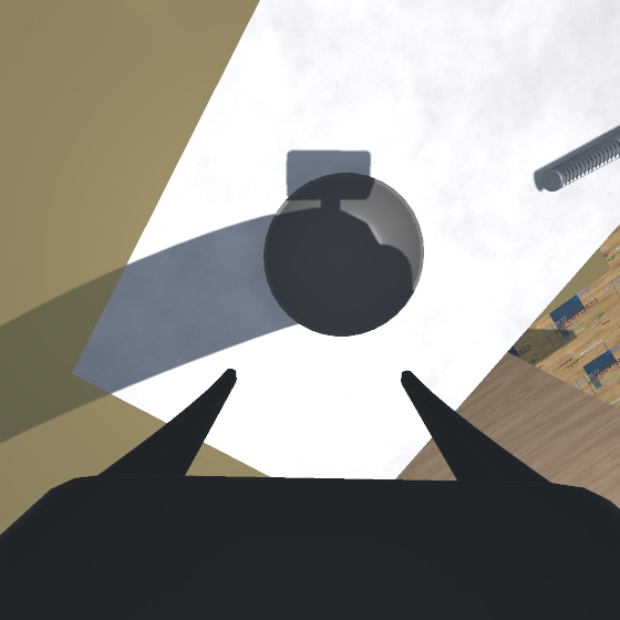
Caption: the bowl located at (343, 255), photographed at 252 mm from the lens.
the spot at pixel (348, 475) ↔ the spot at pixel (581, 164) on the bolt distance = 377 mm
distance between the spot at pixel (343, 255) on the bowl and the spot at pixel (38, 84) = 294 mm
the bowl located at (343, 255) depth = 252 mm
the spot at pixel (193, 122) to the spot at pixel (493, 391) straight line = 756 mm
